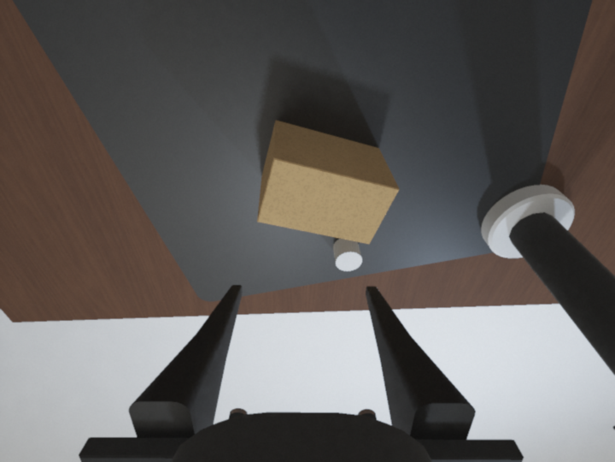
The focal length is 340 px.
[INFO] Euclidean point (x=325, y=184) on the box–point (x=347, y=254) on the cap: 132 millimeters
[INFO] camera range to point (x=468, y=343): 1712 millimeters
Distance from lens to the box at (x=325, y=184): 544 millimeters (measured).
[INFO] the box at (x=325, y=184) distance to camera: 544 millimeters
